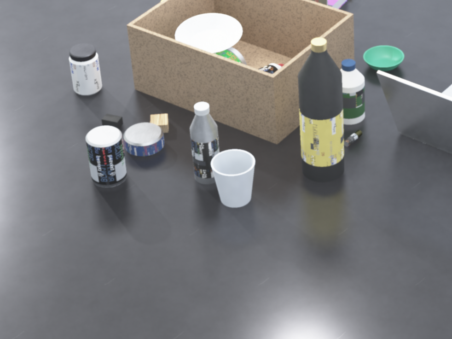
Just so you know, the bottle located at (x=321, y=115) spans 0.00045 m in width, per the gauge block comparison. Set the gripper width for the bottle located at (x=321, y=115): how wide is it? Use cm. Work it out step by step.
0.00045 m can't be right, so I'll go by the picture.
Depth: about 282.6 cm
Edges: (299, 110), (342, 109)
Size in pixels = sqrt((342 - 299)^2 + (110 - 109)^2) = 43 px
Focal length: about 1420 px
Actual size = depth * size in pixels / focal length = 282.6 * 43 / 1420 = 8.6 cm
